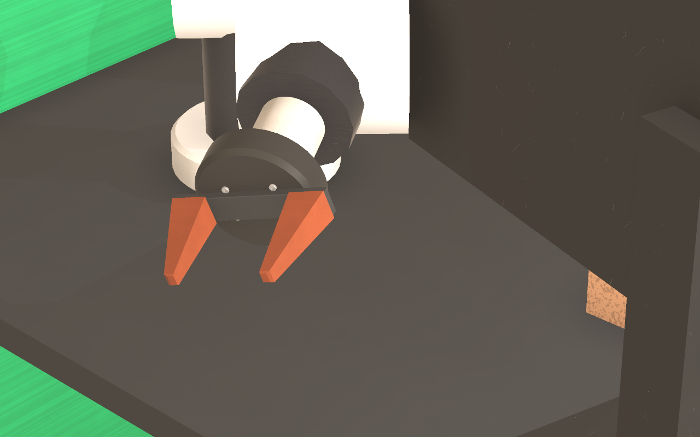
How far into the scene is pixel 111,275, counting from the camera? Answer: 150 centimeters
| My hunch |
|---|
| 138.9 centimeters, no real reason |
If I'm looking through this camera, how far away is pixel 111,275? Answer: 150 centimeters
